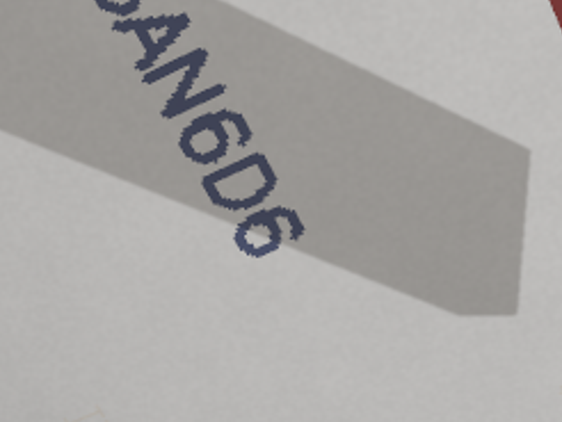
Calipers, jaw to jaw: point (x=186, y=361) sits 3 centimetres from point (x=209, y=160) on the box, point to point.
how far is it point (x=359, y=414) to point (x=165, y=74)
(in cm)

5.6

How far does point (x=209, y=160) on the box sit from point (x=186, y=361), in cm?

3

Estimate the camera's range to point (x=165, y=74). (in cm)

13.2

